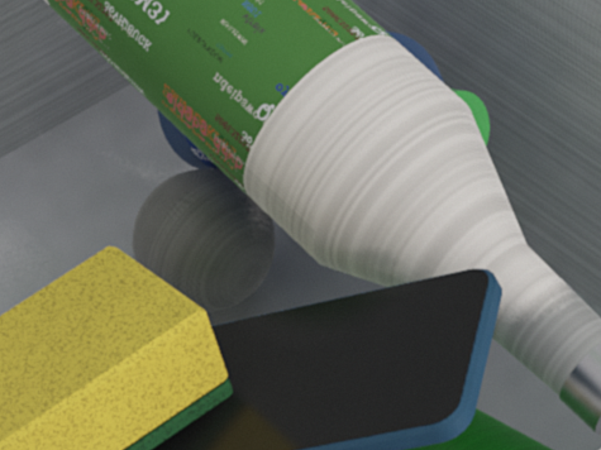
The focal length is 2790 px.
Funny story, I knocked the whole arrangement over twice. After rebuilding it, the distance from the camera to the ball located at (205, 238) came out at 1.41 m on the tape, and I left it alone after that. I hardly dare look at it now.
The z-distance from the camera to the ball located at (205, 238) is 1.41 m.
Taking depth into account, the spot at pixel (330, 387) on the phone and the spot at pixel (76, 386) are 0.11 m apart.
